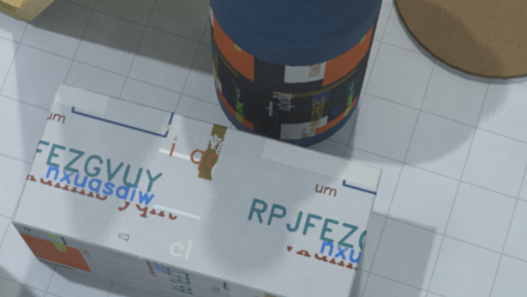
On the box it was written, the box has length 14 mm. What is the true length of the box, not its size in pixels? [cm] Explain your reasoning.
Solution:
14 mm can't be right, so I'll go by the picture.
Depth ≈ 53.5 cm
Edge pixels: (31, 166), (359, 256)
Span in the image = √((359 - 31)² + (256 - 166)²) = 340 px
Focal length ≈ 1330 px
Real span = depth × span in the image / focal length = 53.5 × 340 / 1330 = 13.7 cm
